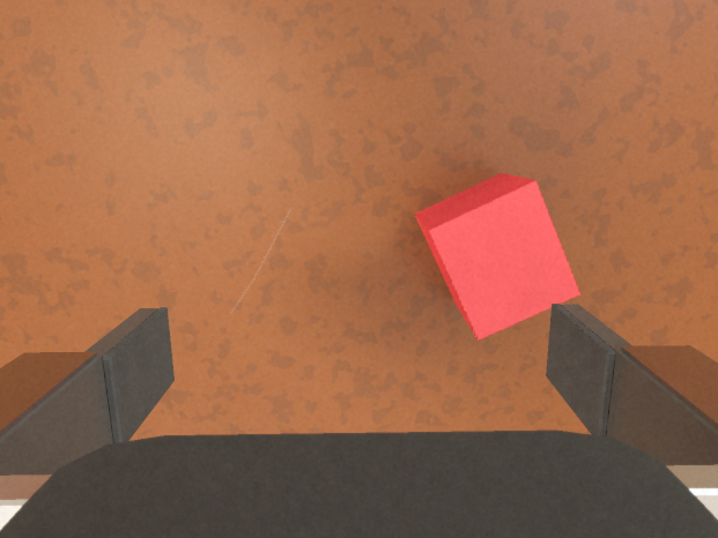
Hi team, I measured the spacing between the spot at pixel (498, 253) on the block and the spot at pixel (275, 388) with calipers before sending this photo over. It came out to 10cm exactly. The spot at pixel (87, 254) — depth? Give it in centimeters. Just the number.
19

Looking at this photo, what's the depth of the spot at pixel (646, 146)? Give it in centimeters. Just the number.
18.2

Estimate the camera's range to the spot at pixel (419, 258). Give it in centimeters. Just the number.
19.1

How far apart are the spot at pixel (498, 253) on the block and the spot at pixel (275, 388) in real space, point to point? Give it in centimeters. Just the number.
10

